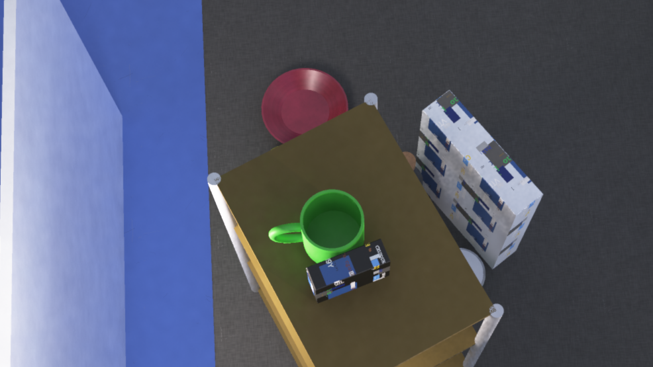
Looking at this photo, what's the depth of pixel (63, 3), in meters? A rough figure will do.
Approximately 3 m.
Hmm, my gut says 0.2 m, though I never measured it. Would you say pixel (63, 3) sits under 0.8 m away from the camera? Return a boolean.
False
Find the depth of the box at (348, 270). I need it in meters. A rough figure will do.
Approximately 1.3 m.
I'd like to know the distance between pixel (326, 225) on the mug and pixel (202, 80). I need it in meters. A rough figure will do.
Approximately 1.6 m.
